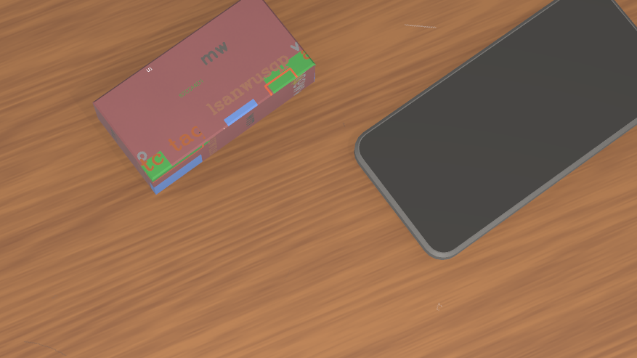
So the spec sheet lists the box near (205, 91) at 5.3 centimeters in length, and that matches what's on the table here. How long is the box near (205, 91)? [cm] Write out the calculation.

True size = 5.3 cm (given)
So the length is 5.3 cm.
